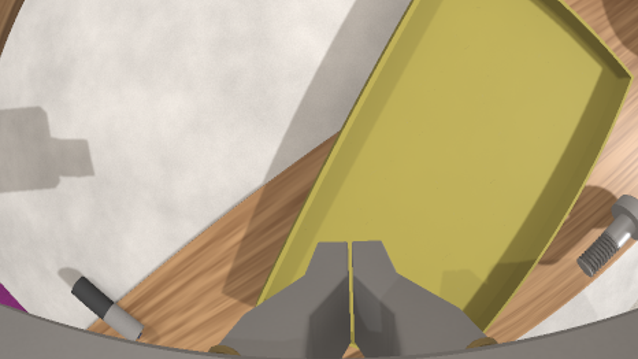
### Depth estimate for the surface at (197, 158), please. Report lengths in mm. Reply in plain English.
191 mm from the camera.

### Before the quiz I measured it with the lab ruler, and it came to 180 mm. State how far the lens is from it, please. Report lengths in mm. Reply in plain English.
180 mm.

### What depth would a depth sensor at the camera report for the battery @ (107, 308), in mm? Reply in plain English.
Depth: 197 mm.

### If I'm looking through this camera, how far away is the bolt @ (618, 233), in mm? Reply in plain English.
The camera is 158 mm from the bolt @ (618, 233).

